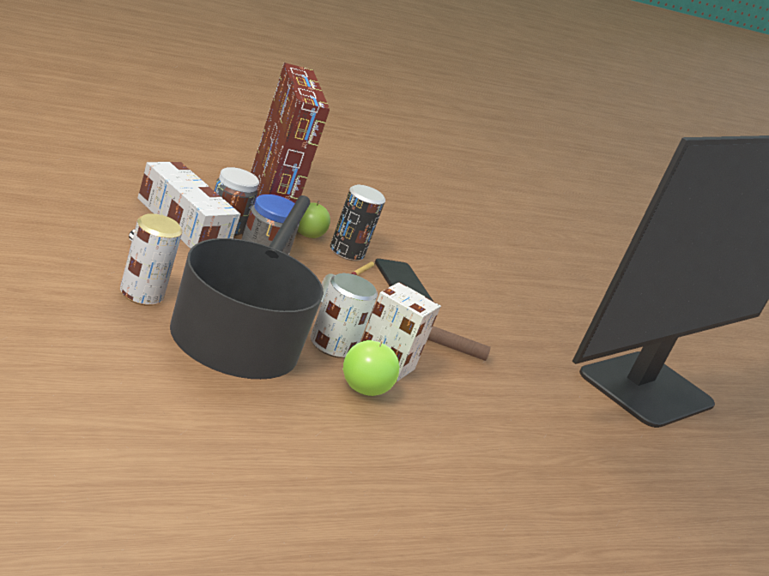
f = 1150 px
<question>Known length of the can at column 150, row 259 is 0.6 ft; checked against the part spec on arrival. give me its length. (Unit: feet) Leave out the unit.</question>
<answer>0.6</answer>
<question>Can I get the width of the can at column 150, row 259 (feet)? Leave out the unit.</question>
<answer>0.3</answer>
